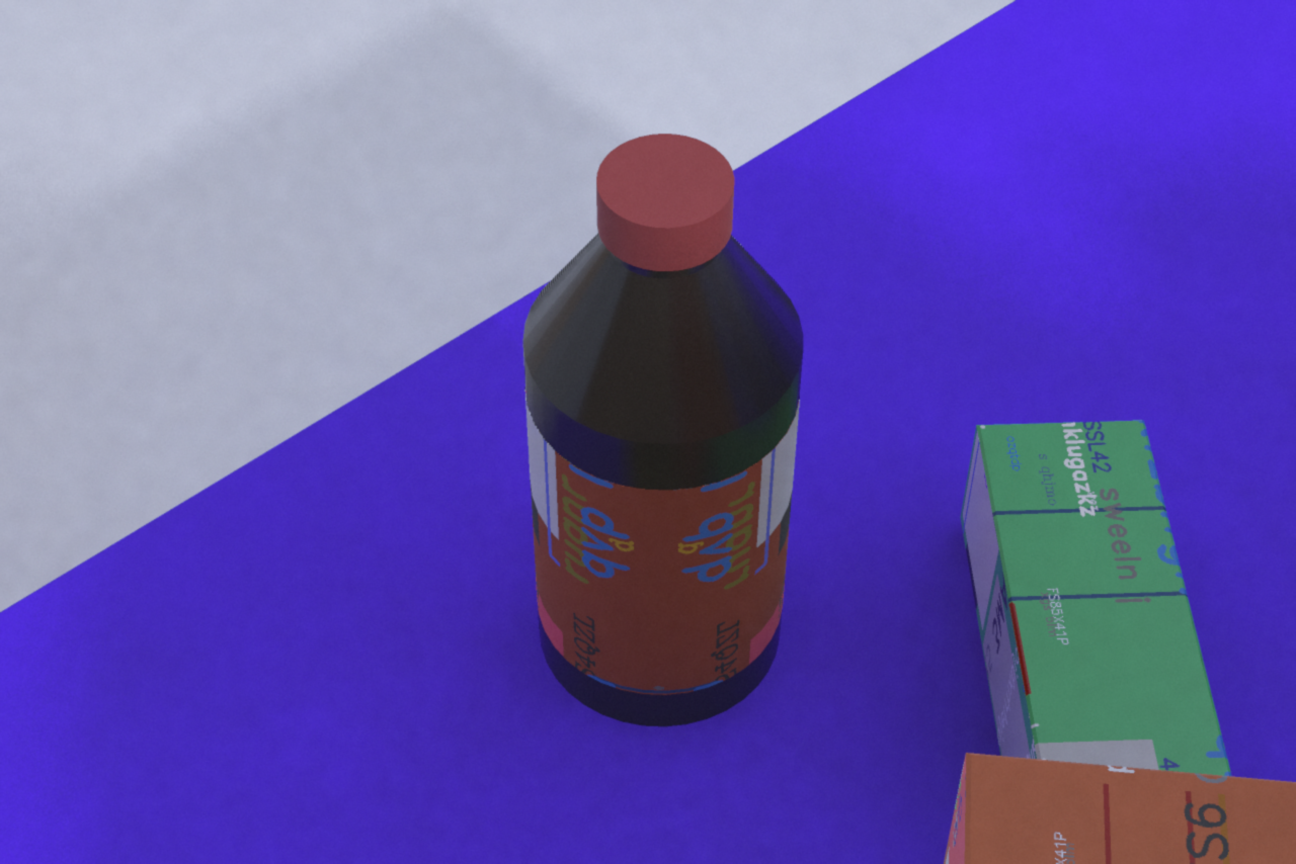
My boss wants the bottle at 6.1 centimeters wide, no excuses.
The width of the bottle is 6.3 centimeters.
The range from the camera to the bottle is 50.5 centimeters.
